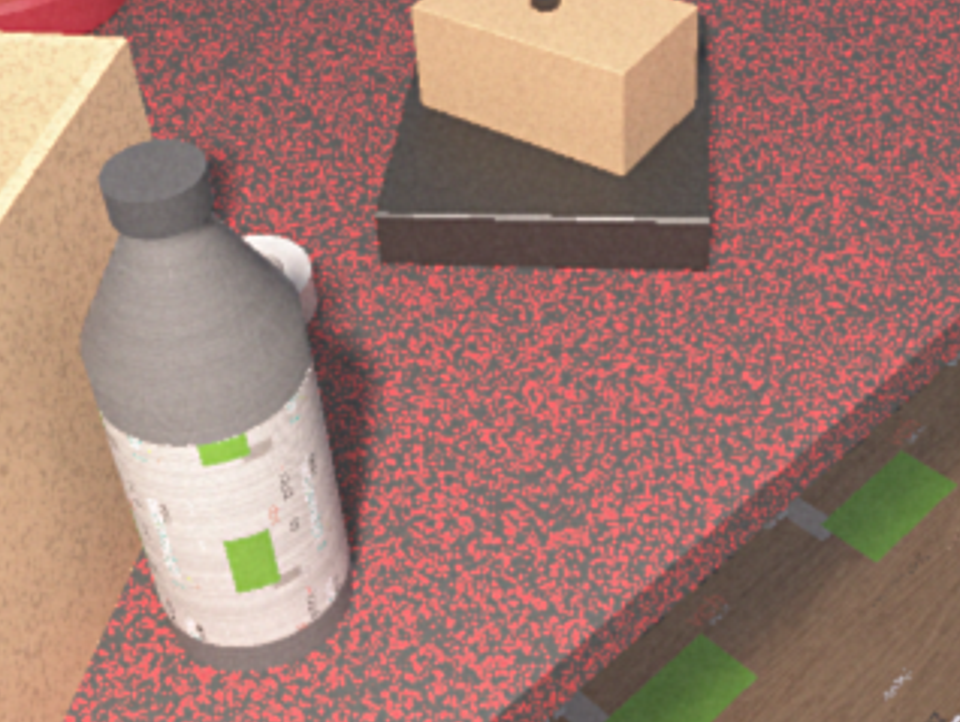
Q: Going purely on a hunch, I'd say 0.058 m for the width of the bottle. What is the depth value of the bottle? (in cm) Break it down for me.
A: True size ≈ 6.4 cm
Endpoints: (104, 425), (314, 384)
Size in the image = √((314 − 104)² + (425 − 384)²) = 214 px
Focal length ≈ 1480 px
Depth = focal length × true size ÷ size in the image = 1480 × 6.4 ÷ 214 = 44.3 cm
